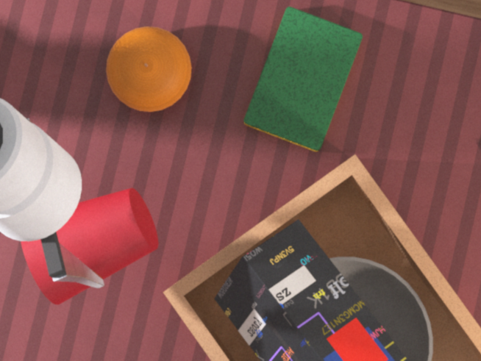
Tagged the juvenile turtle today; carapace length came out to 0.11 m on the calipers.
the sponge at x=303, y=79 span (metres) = 0.11
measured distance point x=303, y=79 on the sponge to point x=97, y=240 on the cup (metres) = 0.28
